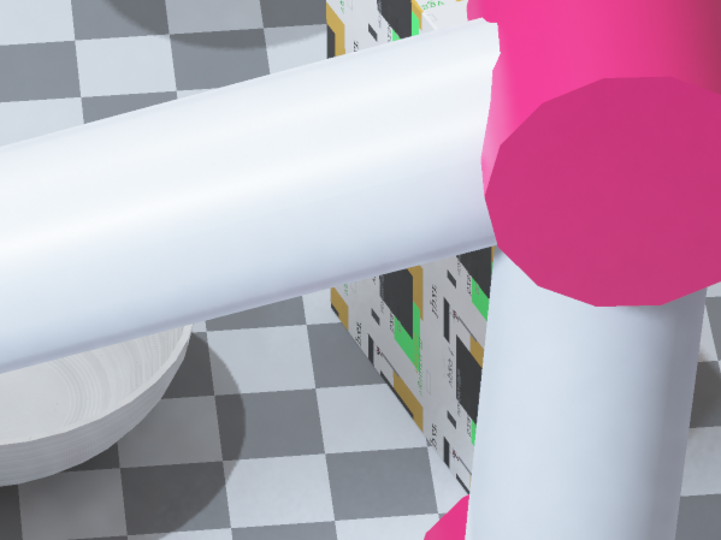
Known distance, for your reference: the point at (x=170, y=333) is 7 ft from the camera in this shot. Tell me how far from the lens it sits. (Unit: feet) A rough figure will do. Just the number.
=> 7
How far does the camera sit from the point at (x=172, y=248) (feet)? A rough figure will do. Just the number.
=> 6
